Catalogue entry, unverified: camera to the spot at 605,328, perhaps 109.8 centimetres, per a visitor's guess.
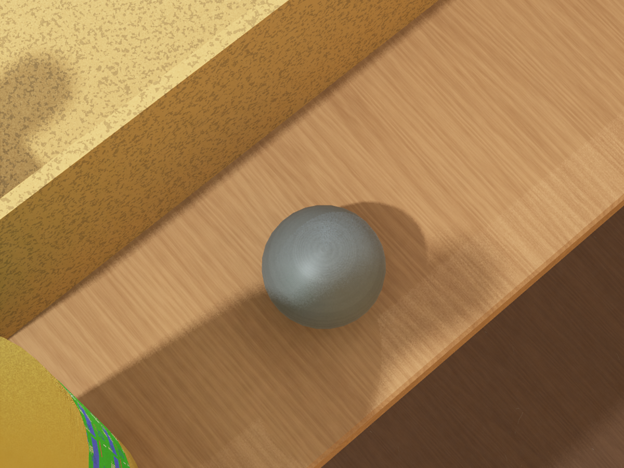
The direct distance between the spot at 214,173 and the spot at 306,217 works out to 7.5 centimetres.
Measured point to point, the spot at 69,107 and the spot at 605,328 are 76.3 centimetres apart.
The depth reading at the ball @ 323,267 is 54.2 centimetres.
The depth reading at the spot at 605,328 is 124.4 centimetres.
